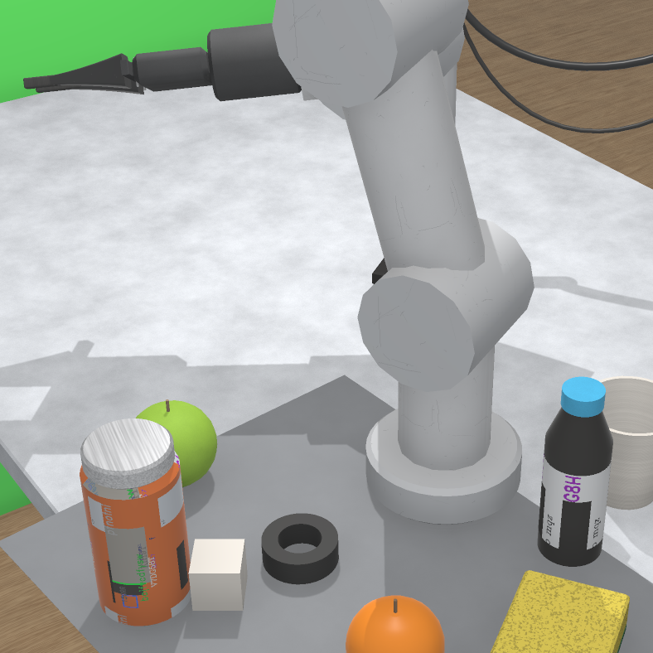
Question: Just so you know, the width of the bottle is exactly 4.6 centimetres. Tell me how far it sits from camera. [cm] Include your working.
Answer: Real size ≈ 4.6 cm (as stated)
Opposite edges: (543, 469), (609, 474)
Size in the image = √((609 - 543)² + (474 - 469)²) = 66 px
Focal length ≈ 1370 px
Depth = focal length · real size / size in the image = 1370 · 4.6 / 66 = 95.5 cm
